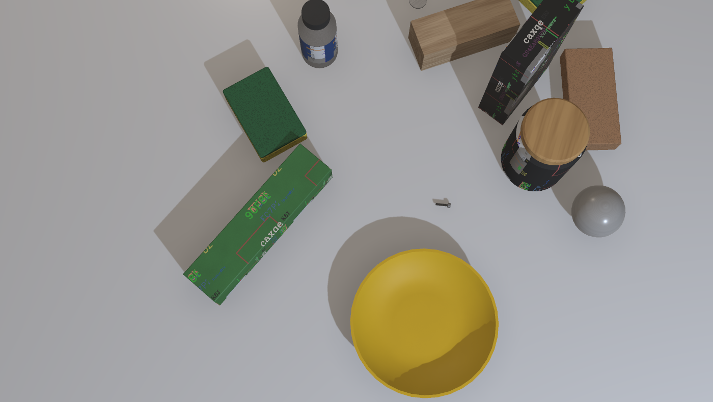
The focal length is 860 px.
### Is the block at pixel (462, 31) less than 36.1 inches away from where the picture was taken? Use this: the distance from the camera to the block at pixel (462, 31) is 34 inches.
yes

